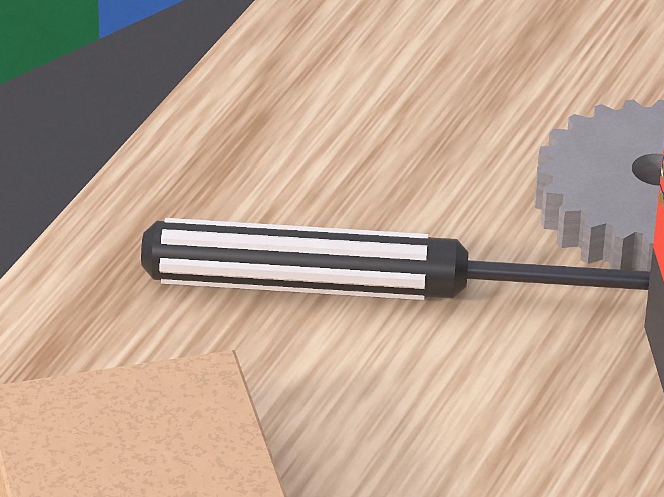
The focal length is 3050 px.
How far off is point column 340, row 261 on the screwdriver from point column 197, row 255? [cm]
About 3.4 cm
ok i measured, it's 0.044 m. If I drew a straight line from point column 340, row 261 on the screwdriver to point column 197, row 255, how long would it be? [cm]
4.4 cm
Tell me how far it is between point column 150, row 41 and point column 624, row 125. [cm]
About 17.2 cm
